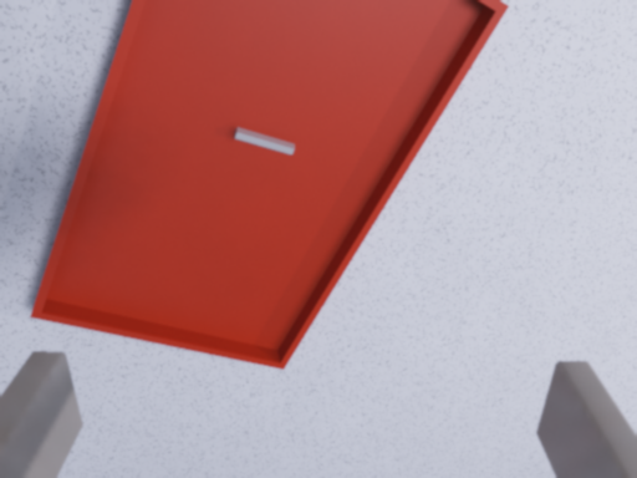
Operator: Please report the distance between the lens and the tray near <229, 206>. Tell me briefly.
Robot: Somewhere near 36.6 centimeters.
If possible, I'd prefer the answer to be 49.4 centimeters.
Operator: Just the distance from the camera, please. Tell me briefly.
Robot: It's roughly 36.6 centimeters from the lens.
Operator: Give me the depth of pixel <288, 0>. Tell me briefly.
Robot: 30.3 centimeters.
